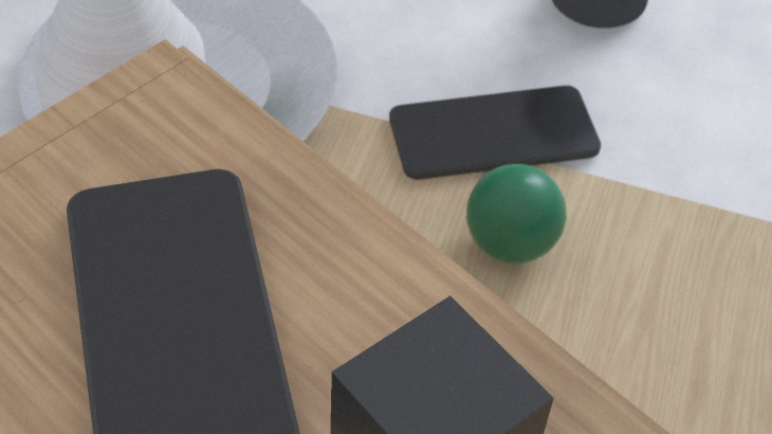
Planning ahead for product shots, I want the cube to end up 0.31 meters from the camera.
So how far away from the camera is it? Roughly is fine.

about 0.39 meters

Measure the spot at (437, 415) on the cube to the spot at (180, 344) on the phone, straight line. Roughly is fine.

about 0.11 meters

